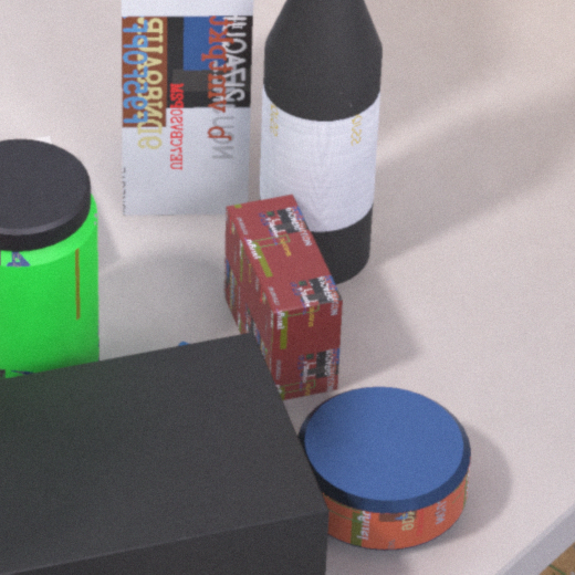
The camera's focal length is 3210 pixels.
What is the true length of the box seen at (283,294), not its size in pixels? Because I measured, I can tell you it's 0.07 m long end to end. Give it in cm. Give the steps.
Actual size = 7.0 cm (your figure)
So the length is 7.0 cm.
